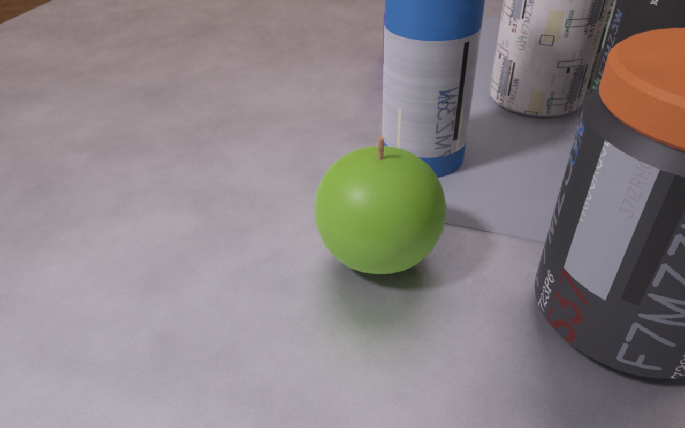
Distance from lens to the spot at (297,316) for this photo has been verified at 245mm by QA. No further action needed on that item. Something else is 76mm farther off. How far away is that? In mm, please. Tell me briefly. That would be 321mm.
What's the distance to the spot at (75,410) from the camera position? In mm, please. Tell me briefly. Along the camera's viewing axis, the spot at (75,410) is 210mm out.
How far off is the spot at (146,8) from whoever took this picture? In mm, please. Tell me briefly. The distance between the lens and the spot at (146,8) is 631mm.
